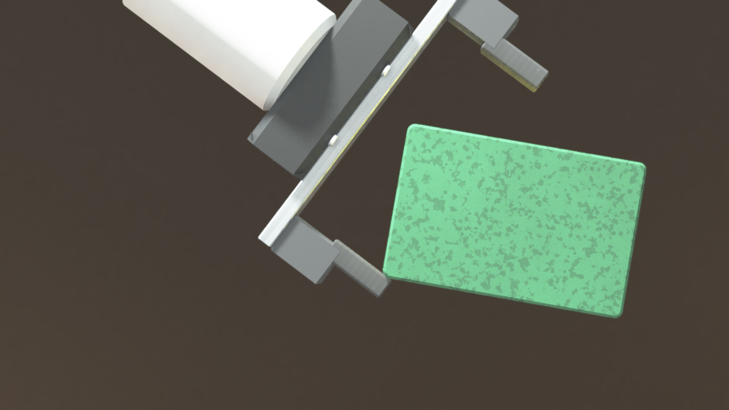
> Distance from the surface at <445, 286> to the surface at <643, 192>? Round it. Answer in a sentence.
As the crow flies, the surface at <643, 192> to the surface at <445, 286> is 49 centimeters.
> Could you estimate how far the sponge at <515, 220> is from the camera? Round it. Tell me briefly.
The sponge at <515, 220> sits 59 centimeters from the camera.
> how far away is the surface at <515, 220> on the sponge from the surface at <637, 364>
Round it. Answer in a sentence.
The straight-line distance between the surface at <515, 220> on the sponge and the surface at <637, 364> is 83 centimeters.
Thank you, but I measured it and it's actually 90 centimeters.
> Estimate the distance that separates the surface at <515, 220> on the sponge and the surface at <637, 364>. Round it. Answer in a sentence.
The vector from the surface at <515, 220> on the sponge to the surface at <637, 364> has a length of 90 centimeters.
